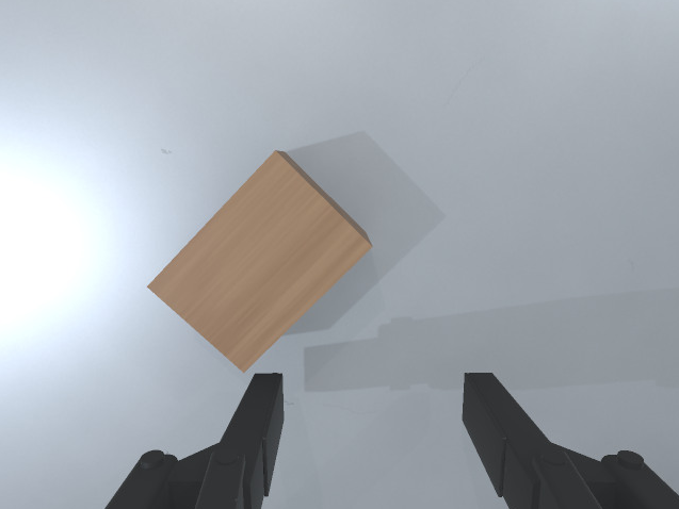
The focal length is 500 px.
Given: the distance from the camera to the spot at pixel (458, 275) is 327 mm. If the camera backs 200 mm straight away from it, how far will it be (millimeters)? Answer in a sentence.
That would be 527 mm.

